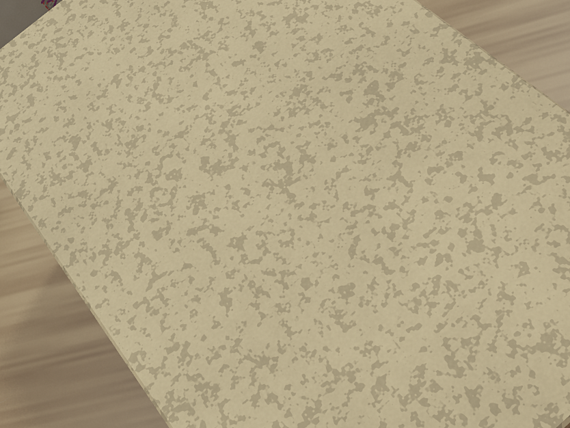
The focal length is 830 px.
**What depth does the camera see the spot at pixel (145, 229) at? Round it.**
20 centimeters.

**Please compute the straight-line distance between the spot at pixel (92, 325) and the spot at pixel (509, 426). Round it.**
17 centimeters.

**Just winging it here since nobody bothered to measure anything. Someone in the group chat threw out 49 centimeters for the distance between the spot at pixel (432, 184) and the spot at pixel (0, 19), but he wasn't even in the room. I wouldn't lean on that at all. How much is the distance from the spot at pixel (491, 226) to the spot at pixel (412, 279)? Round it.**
2 centimeters.

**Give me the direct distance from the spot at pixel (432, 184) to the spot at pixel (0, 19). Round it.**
23 centimeters.

